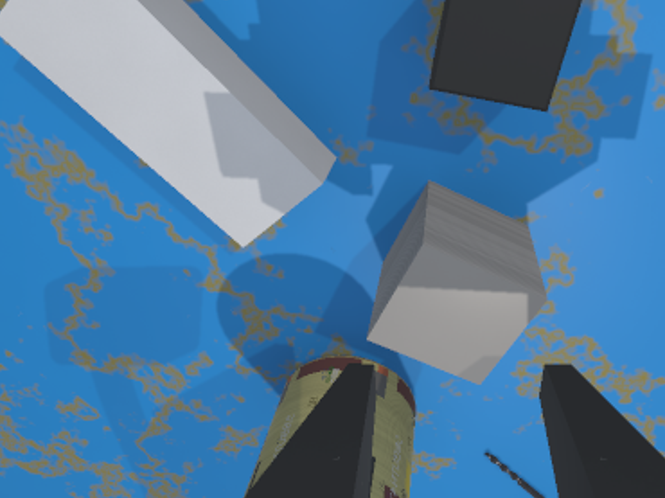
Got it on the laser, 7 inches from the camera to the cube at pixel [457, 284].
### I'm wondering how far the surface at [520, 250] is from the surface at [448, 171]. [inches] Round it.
2

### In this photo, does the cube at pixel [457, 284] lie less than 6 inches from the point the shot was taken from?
No

